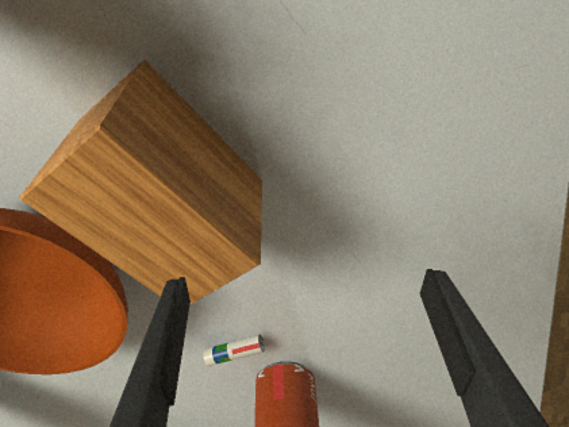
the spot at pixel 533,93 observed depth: 231mm
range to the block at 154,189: 173mm
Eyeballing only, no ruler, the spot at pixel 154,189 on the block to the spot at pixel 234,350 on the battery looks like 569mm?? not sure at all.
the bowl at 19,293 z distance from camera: 310mm
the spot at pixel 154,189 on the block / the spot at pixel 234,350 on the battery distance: 213mm
